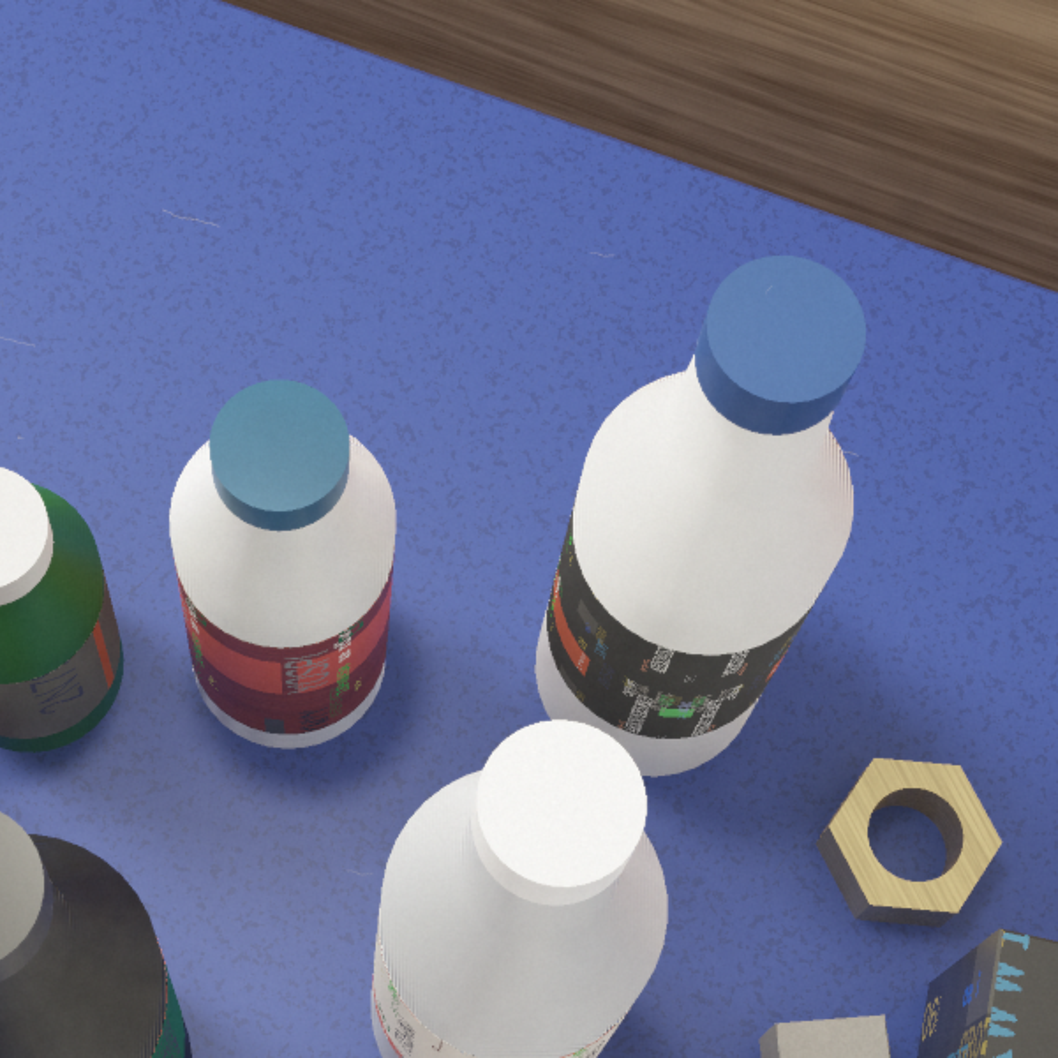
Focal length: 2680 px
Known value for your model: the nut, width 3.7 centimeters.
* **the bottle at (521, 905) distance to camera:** 47.6 centimeters
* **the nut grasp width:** 3.7 centimeters
